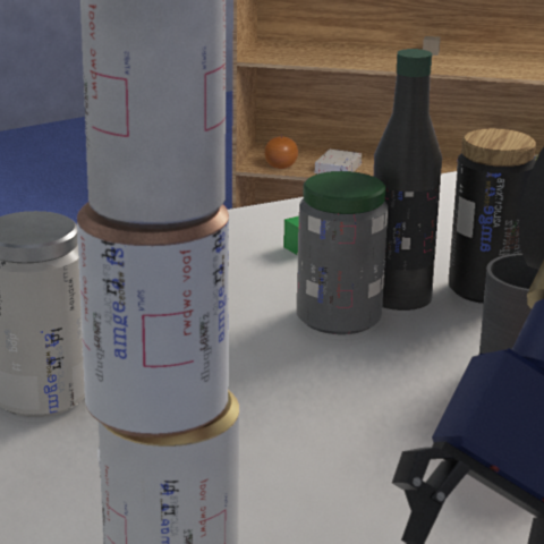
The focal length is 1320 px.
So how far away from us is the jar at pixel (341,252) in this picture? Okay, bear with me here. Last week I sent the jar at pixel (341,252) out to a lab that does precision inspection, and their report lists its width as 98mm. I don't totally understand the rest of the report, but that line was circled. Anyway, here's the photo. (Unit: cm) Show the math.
Real span = 9.8 cm (as stated)
Edge pixels: (298, 251), (385, 253)
Apparent span = √((385 − 298)² + (253 − 251)²) = 87 px
Depth = focal length × real span ÷ apparent span = 1320 × 9.8 ÷ 87 = 148.7 cm
